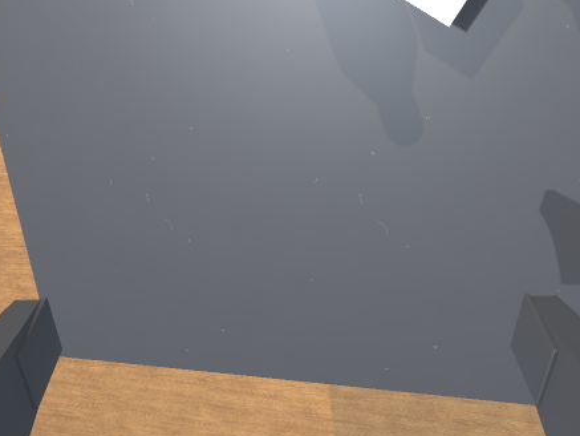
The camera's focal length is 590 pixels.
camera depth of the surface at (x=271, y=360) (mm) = 641
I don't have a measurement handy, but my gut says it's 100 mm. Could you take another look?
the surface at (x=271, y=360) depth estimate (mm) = 641
